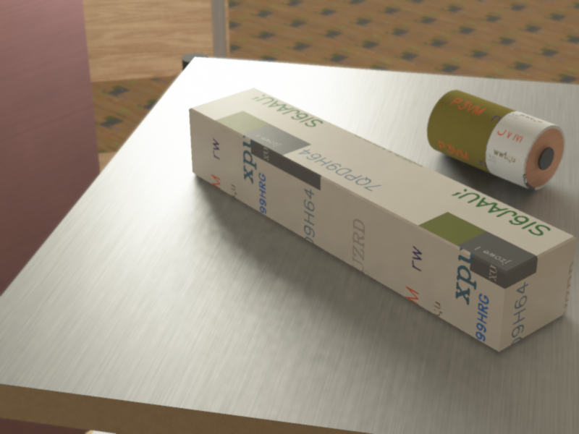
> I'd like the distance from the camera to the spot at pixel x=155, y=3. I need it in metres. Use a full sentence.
The distance between the lens and the spot at pixel x=155, y=3 is 2.205 m.
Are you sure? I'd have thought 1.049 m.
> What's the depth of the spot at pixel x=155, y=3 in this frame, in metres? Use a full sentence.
The spot at pixel x=155, y=3 has a depth from the camera of 2.205 m.
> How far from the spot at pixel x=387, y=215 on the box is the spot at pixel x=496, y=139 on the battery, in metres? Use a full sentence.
The Euclidean distance from the spot at pixel x=496, y=139 on the battery to the spot at pixel x=387, y=215 on the box measures 0.109 m.
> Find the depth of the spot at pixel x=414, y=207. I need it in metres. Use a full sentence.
The distance from the camera to the spot at pixel x=414, y=207 is 0.453 m.
